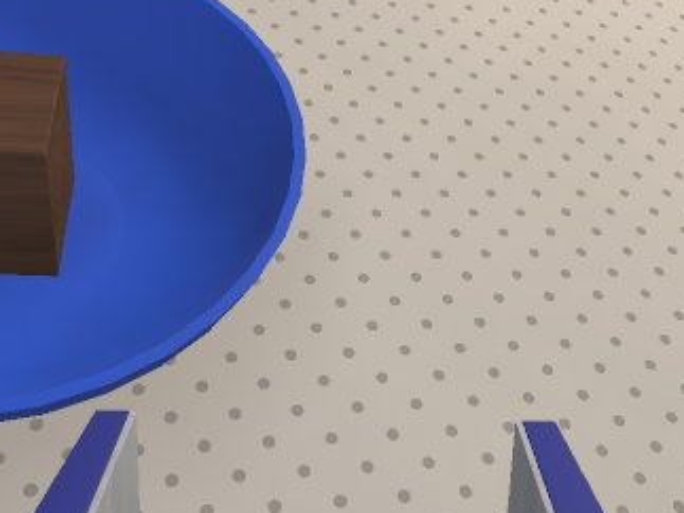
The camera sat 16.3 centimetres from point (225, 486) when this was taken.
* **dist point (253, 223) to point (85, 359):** 3.9 centimetres
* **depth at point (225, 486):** 16.3 centimetres
